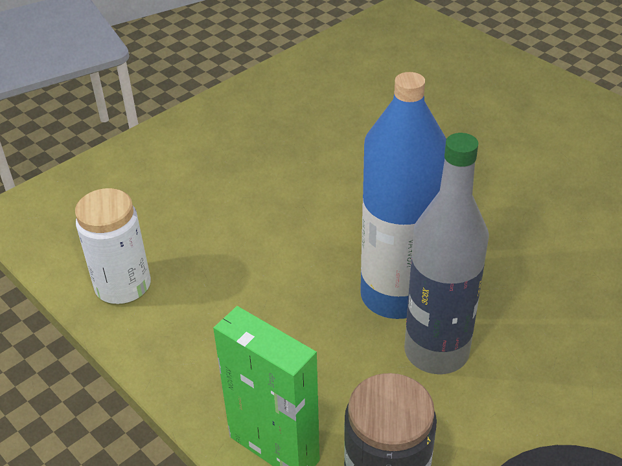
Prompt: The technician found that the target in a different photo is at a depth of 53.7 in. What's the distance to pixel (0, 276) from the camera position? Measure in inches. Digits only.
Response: 94.1

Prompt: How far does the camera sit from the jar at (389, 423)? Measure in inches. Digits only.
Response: 31.8

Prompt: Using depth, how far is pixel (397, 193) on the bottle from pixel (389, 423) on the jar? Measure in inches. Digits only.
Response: 9.6

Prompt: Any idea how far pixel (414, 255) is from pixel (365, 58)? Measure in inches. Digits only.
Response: 25.9

